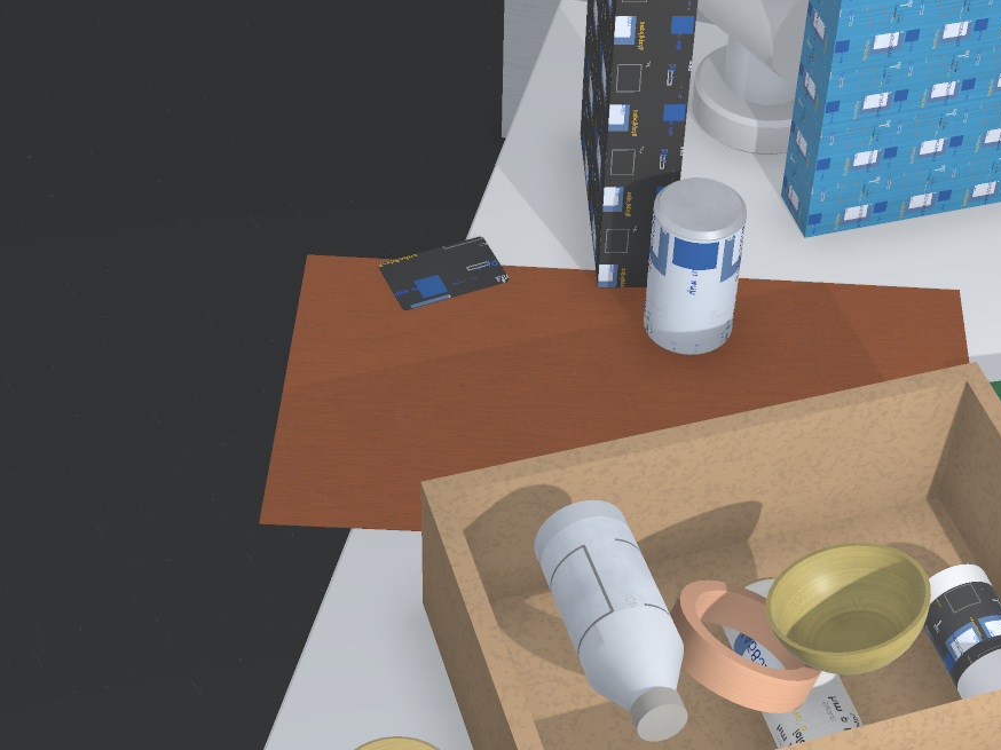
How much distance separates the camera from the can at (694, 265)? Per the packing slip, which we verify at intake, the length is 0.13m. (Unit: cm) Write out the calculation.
True span ≈ 13.0 cm, as given
Opposite edges: (682, 352), (704, 178)
Span in the image = sqrt((704 - 682)^2 + (352 - 178)^2) = 175 px
Focal length ≈ 2150 px
Depth = focal length * true span / span in the image = 2150 * 13.0 / 175 = 159.7 cm
